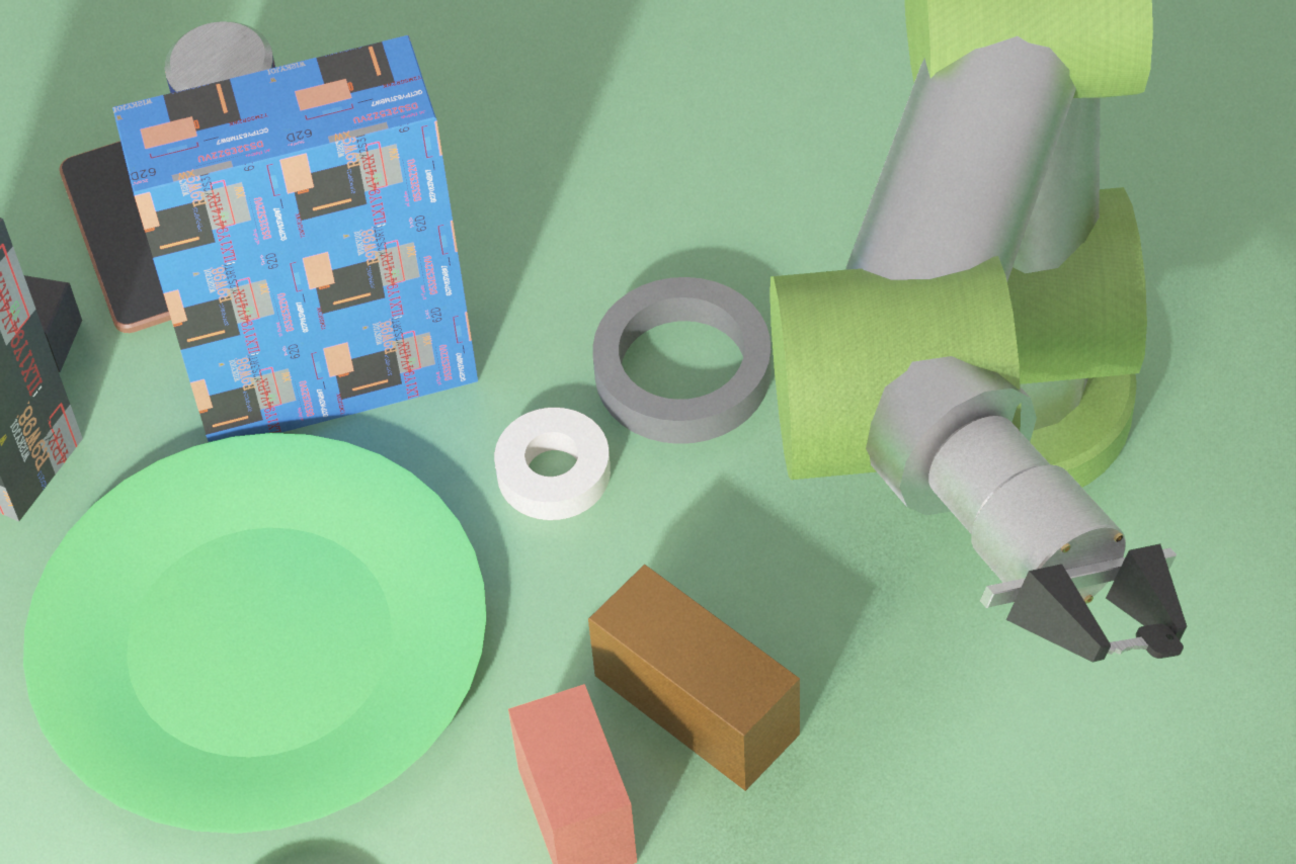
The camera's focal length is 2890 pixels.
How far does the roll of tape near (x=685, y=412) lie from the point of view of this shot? roughly 5.6 ft
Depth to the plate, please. roughly 5.4 ft
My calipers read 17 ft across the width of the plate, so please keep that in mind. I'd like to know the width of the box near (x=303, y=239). roughly 0.5 ft
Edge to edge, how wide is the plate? 17 ft can't be right. It looks like about 0.9 ft.
